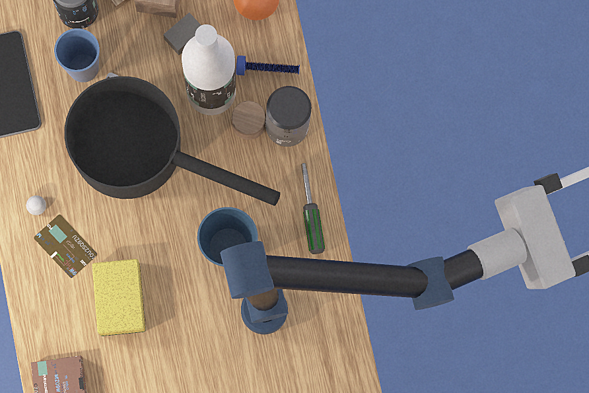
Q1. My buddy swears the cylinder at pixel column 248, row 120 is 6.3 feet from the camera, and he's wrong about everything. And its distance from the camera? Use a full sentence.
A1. The camera sees the cylinder at pixel column 248, row 120 at a depth of 8 feet.

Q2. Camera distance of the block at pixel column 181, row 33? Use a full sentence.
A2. The block at pixel column 181, row 33 is at a depth of 8.1 feet.

